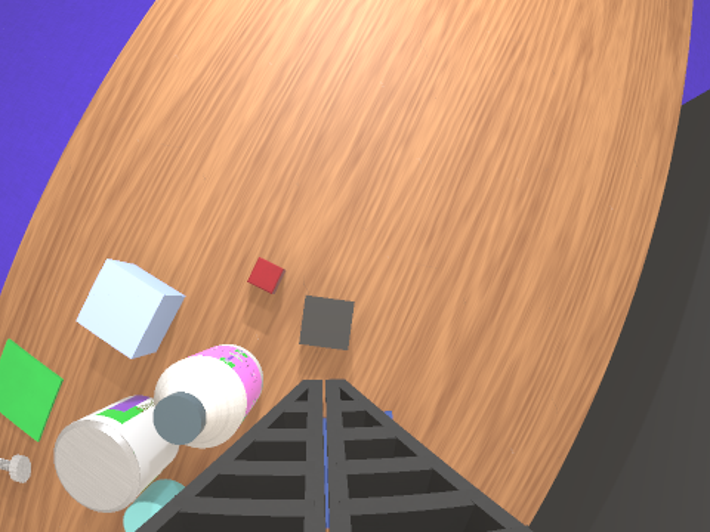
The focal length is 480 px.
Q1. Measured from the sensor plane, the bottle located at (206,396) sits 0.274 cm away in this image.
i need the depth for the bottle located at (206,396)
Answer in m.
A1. 0.274 cm can't be right. It looks like about 0.274 meters.

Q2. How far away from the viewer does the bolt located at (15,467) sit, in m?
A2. about 0.356 meters

